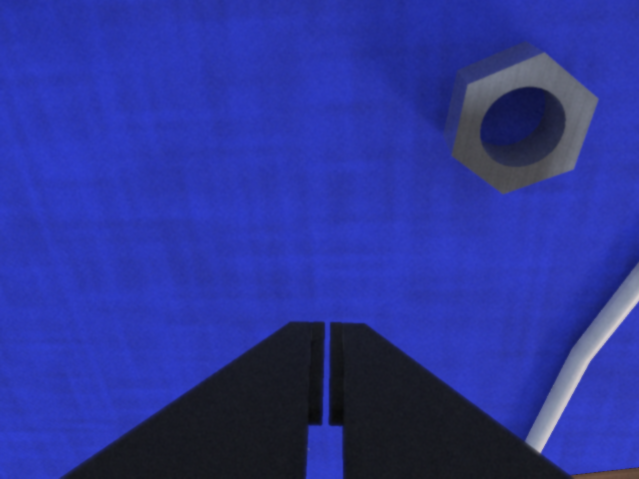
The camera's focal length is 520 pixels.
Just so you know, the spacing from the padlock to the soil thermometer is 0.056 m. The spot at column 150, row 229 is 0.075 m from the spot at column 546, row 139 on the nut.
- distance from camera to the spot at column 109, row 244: 0.107 m
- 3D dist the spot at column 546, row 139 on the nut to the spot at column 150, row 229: 0.075 m
